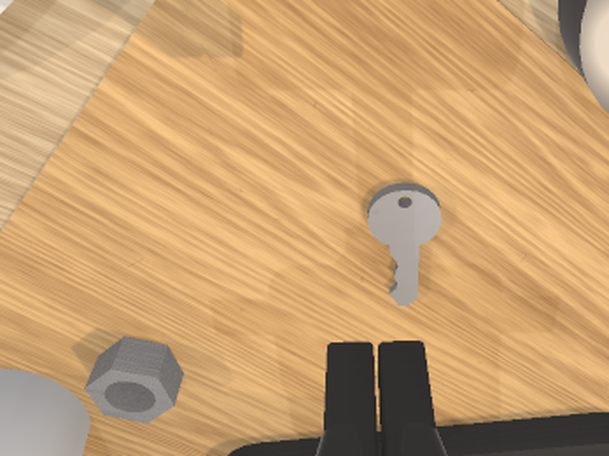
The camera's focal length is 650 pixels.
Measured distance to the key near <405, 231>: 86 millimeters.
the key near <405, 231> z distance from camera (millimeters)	86
